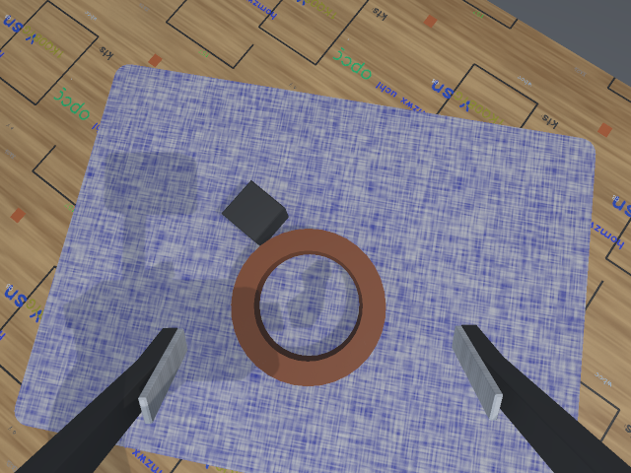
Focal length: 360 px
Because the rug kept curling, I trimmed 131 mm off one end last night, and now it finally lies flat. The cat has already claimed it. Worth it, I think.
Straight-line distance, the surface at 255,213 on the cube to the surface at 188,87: 139 mm.
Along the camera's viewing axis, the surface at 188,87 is 305 mm out.
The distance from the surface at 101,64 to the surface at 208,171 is 139 mm.
